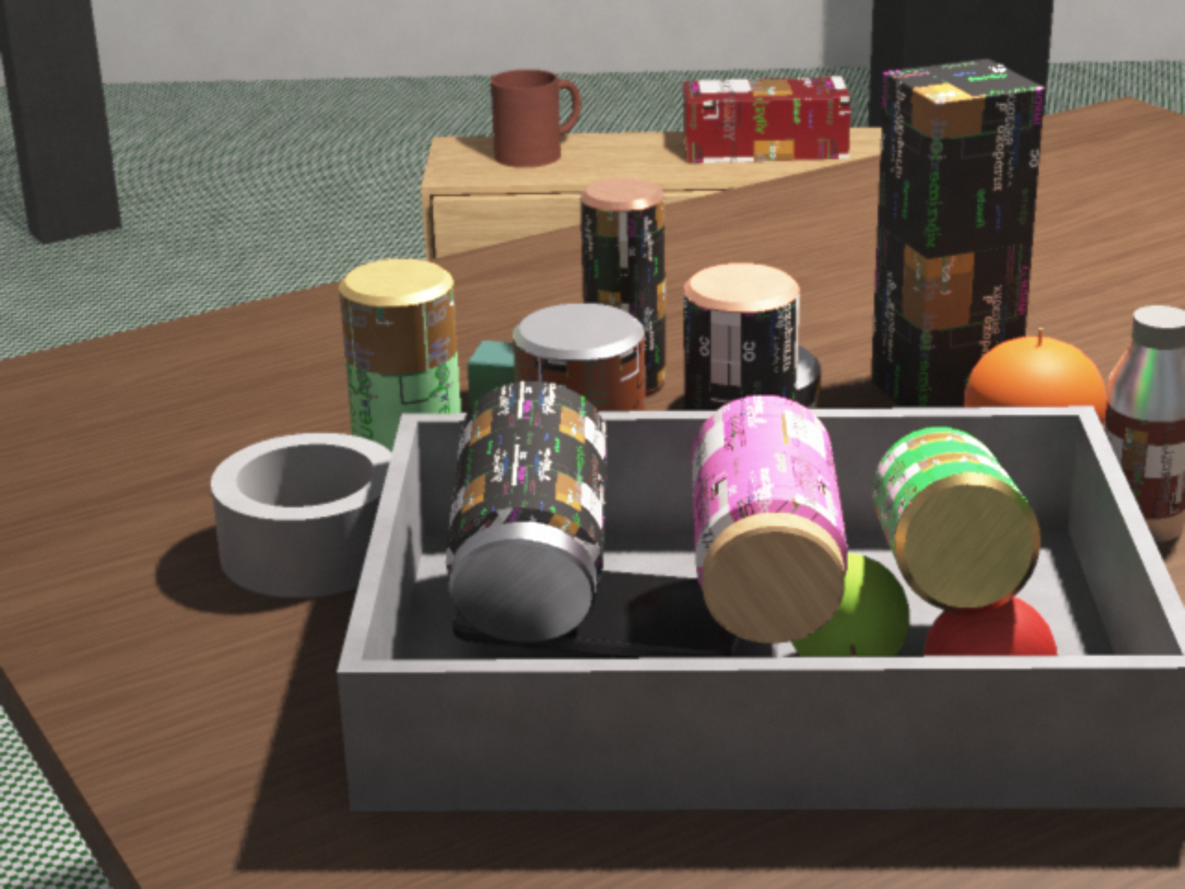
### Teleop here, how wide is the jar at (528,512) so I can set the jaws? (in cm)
Looks like 7.5 centimetres.

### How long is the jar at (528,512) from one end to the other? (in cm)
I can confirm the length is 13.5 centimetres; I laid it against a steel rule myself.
13.5 centimetres, as you mentioned.

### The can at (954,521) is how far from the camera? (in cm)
The depth is 91.3 centimetres.

